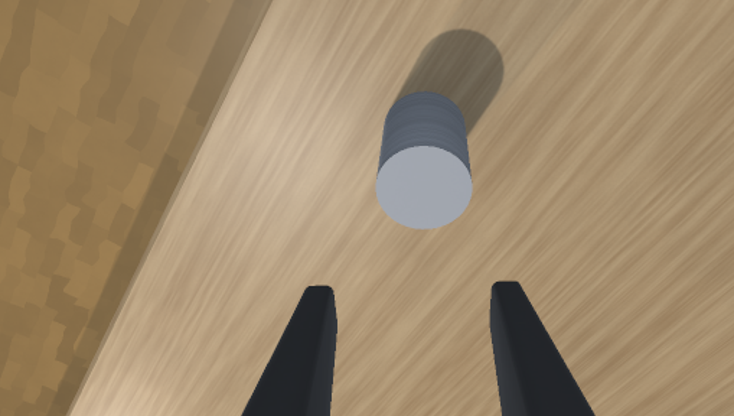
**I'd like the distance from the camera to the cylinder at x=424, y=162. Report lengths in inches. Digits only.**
6.6

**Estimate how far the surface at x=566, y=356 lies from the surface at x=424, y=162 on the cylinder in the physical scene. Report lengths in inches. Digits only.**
5.4

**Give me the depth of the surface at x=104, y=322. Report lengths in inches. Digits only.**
49.3

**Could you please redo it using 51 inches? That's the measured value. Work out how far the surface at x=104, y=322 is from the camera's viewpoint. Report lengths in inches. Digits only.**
51

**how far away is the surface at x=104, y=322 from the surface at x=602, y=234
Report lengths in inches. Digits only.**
49.6

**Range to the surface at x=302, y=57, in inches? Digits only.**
8

